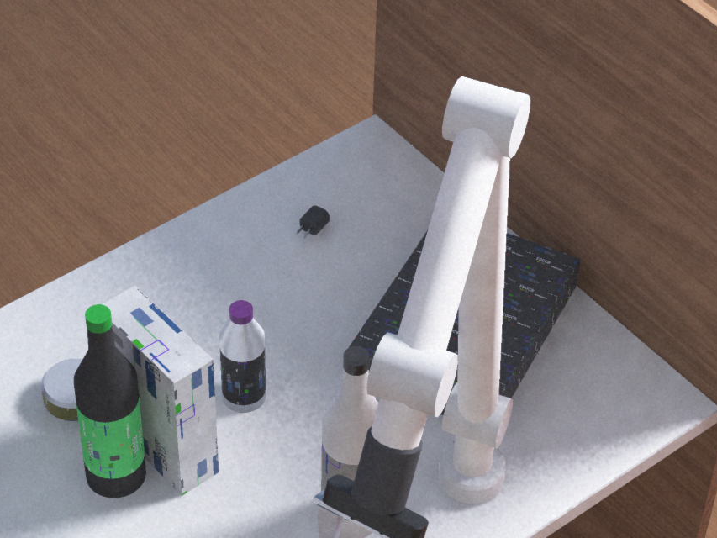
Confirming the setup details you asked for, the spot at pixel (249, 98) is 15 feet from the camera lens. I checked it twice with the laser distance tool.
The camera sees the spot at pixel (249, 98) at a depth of 15 feet.
